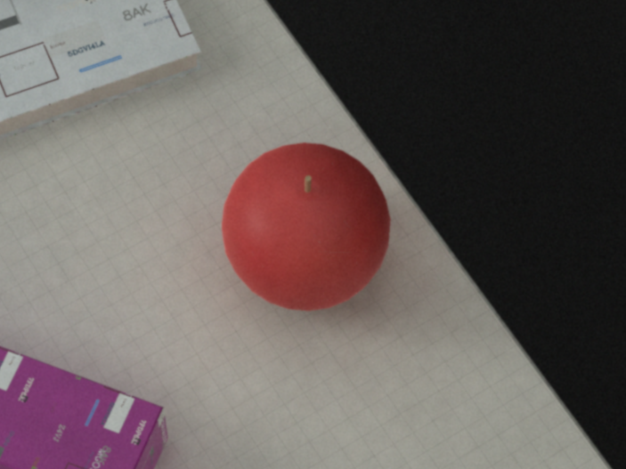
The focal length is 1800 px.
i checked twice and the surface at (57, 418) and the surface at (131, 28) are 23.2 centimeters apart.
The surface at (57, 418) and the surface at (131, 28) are 23.2 centimeters apart.
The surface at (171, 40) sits 95.2 centimeters from the camera.
